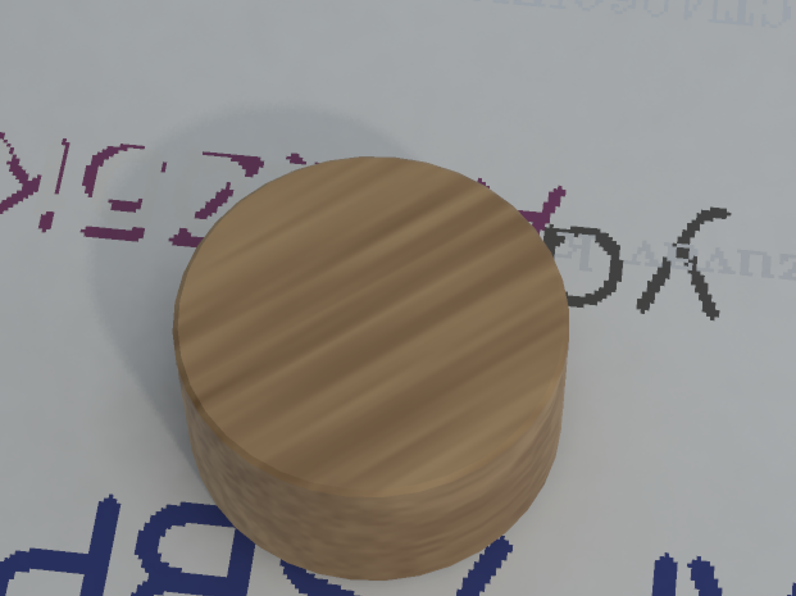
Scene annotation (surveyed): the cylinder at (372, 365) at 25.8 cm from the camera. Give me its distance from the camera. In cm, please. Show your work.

Depth ~ 25.8 cm (from the question)
Answer: 25.8 cm
